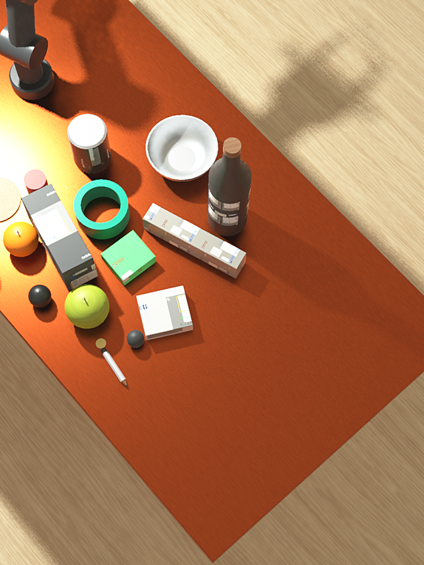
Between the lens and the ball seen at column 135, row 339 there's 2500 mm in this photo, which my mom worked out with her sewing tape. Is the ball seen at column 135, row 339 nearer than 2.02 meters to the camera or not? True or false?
false

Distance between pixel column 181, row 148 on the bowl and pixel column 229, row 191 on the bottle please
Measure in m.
approx. 0.38 meters

